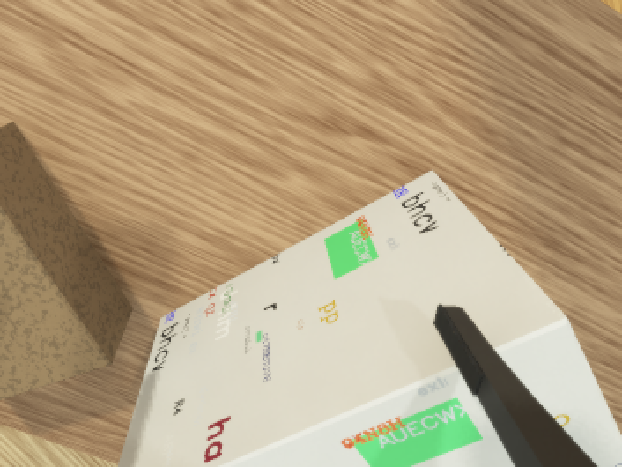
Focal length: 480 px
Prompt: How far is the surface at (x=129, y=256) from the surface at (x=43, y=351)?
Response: Roughly 4.7 centimetres.

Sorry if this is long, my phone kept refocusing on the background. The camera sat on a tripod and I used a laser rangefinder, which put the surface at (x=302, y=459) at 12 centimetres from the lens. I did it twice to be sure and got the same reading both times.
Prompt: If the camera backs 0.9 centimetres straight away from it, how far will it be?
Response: 12.9 centimetres.

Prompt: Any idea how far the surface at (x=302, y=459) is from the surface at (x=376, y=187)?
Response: Roughly 9.9 centimetres.

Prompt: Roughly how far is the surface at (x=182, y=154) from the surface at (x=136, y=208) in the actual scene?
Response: Roughly 2.9 centimetres.

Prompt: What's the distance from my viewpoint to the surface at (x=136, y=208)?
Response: Roughly 17.5 centimetres.

